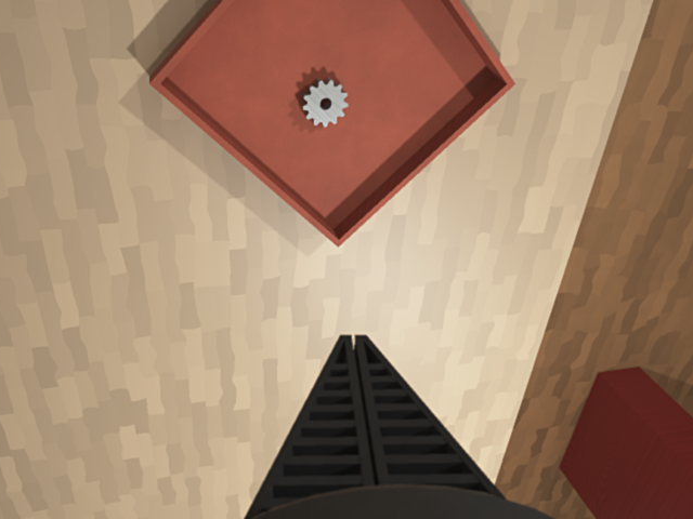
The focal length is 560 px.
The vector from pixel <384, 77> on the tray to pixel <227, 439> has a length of 38 cm.
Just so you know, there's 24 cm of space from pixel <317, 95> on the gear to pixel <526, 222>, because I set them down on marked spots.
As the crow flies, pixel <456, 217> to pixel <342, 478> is 43 cm.
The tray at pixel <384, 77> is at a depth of 41 cm.
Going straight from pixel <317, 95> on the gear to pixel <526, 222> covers 24 cm.
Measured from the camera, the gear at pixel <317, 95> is 39 cm away.
